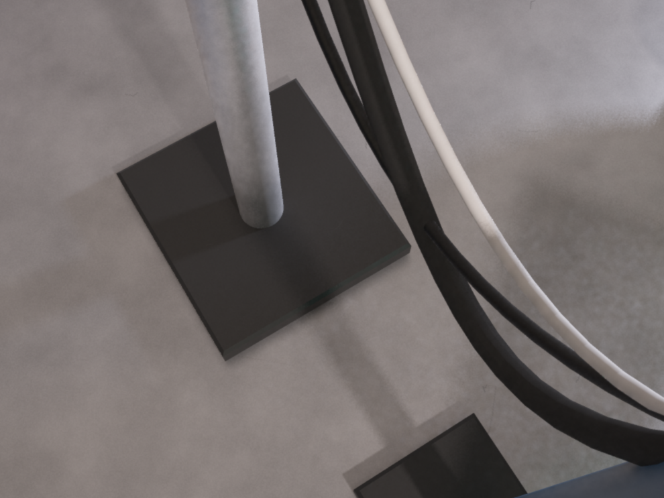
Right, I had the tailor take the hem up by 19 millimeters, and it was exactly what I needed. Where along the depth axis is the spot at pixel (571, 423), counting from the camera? 187 millimeters
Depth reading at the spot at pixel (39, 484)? 431 millimeters
